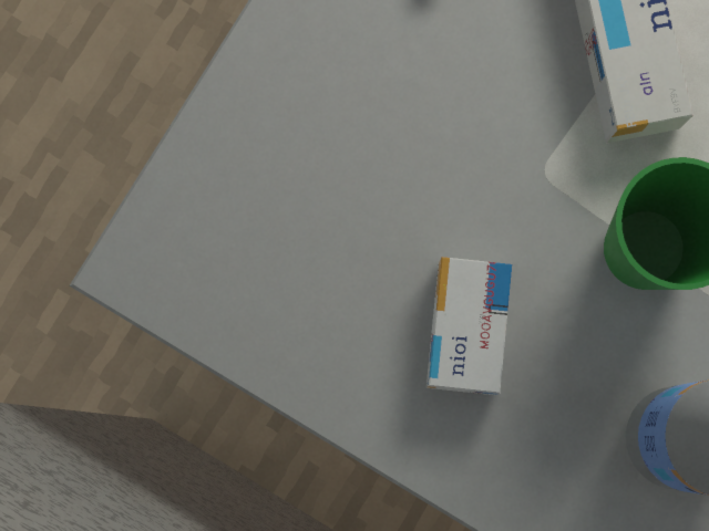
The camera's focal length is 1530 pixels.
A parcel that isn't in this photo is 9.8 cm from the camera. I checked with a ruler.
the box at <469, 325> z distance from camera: 86.4 cm
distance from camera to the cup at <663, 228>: 89.8 cm
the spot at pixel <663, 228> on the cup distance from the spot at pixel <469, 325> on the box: 13.4 cm
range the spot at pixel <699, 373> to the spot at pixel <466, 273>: 15.2 cm
